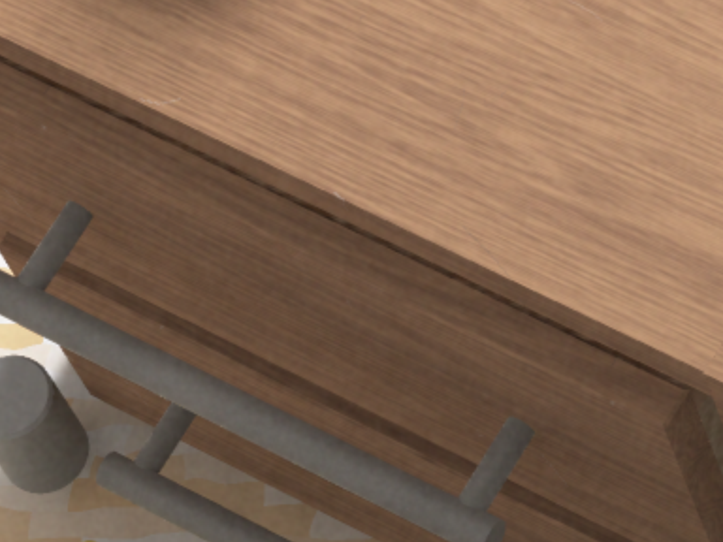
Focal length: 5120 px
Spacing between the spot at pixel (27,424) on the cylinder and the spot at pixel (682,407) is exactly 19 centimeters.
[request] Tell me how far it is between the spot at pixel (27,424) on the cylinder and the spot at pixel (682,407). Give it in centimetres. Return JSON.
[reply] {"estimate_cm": 19}
